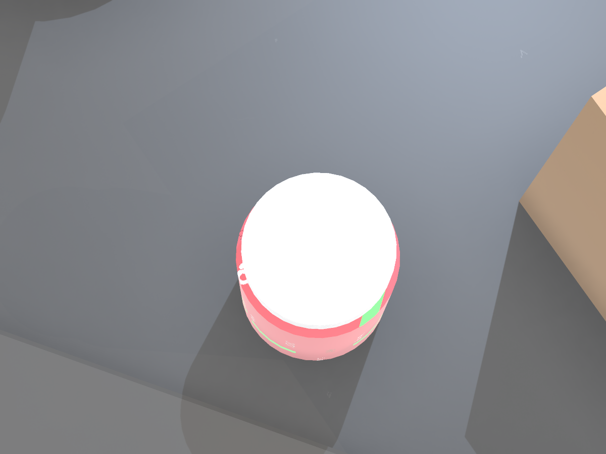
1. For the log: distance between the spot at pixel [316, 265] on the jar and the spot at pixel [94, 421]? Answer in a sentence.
As the crow flies, the spot at pixel [316, 265] on the jar to the spot at pixel [94, 421] is 0.142 meters.
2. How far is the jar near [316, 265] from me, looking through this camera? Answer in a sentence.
The jar near [316, 265] has a depth from the camera of 0.594 meters.
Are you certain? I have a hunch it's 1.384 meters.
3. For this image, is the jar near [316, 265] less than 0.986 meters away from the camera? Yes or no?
yes
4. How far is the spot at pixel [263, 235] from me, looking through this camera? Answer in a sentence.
The z-distance from the camera to the spot at pixel [263, 235] is 0.596 meters.
